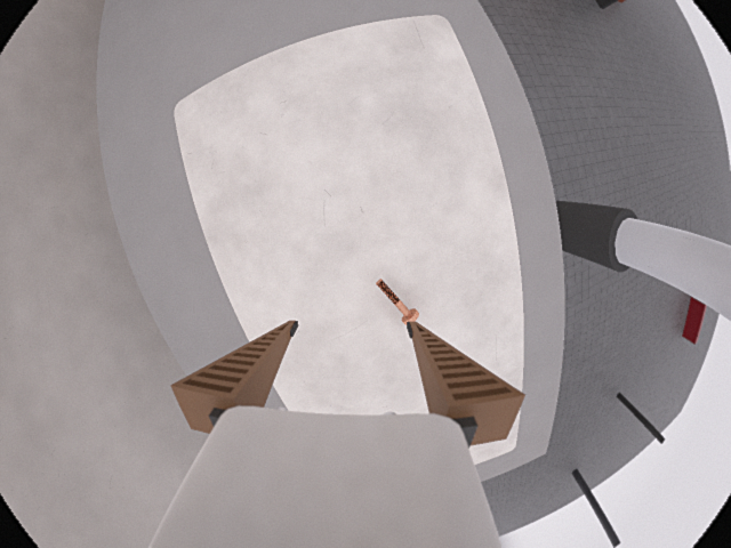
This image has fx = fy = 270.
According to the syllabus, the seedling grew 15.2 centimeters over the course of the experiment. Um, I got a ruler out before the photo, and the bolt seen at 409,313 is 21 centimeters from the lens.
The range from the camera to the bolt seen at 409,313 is 21 centimeters.
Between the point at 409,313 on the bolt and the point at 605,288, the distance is 115 centimeters.
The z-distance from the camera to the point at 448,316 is 22.2 centimeters.
